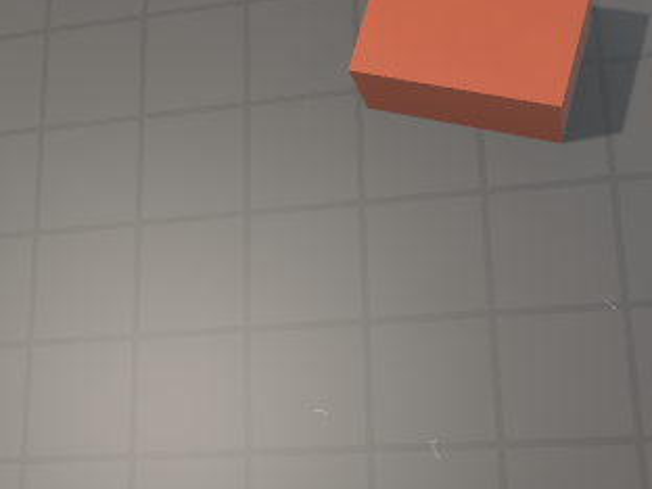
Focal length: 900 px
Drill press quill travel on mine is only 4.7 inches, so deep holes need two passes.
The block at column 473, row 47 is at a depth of 11.6 inches.
